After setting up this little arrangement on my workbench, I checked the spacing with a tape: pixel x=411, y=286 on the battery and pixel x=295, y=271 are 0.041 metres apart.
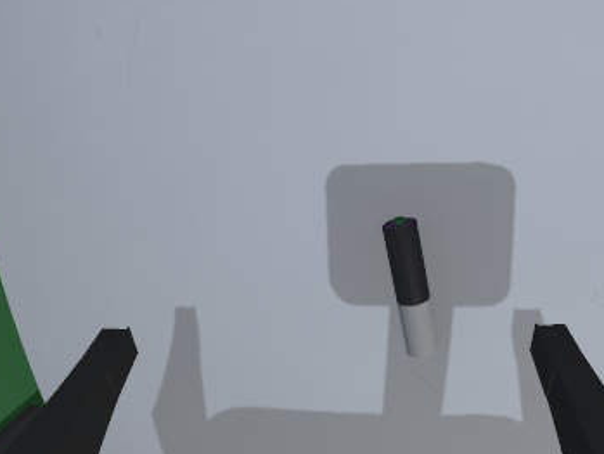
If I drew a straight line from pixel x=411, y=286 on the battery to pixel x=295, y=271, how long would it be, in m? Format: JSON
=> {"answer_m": 0.041}
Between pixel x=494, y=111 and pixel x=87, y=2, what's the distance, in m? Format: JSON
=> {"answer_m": 0.141}
